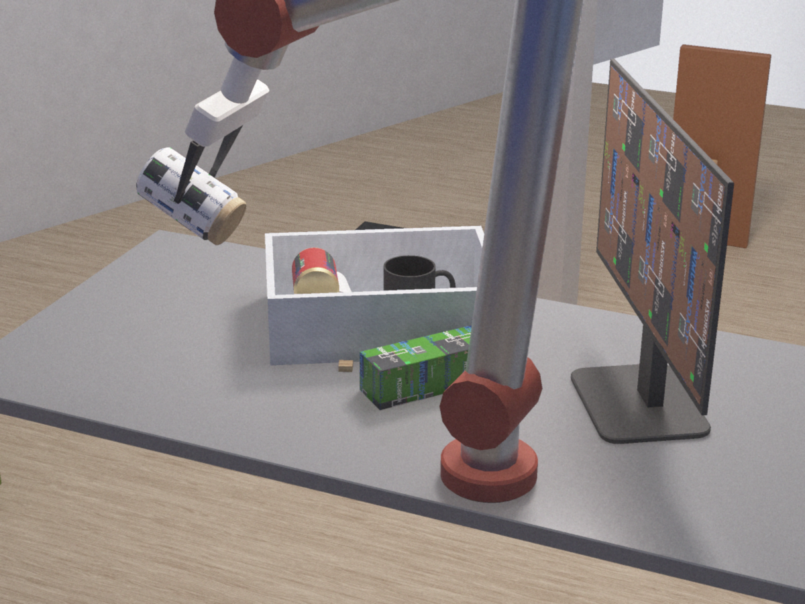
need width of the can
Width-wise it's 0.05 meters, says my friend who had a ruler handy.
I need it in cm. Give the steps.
Physical span ≈ 5.0 cm (as stated)
Answer: 5.0 cm
